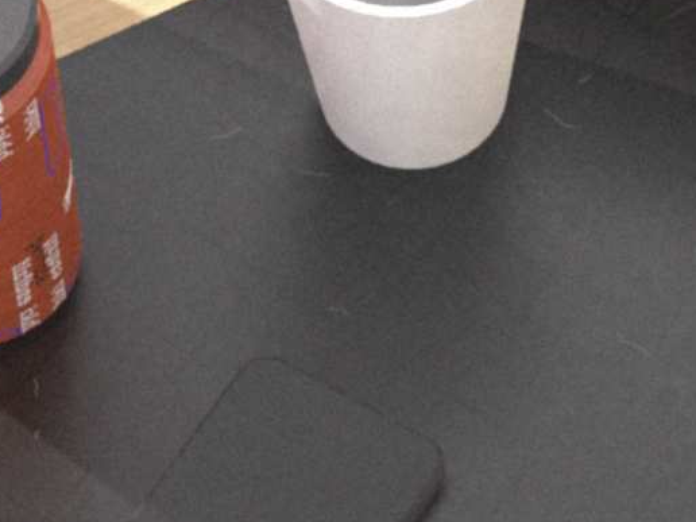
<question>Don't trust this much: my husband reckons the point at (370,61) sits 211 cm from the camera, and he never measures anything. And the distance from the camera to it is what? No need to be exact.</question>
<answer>195 cm</answer>
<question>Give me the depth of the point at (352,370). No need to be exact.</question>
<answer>198 cm</answer>
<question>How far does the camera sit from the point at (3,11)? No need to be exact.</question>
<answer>188 cm</answer>
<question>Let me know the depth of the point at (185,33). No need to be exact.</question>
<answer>204 cm</answer>
